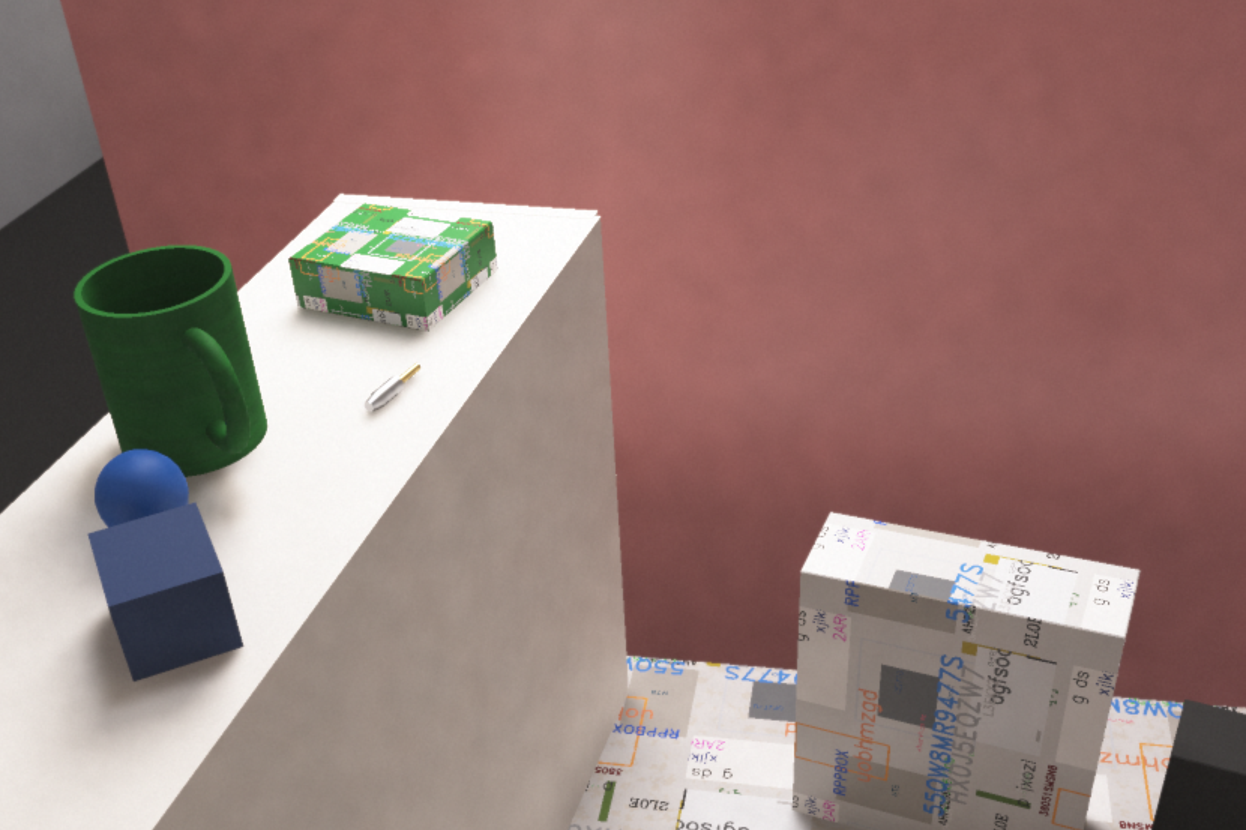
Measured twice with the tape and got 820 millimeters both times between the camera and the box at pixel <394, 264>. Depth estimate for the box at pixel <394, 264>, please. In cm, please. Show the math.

Depth ≈ 82.0 cm, as given
Answer: 82.0 cm
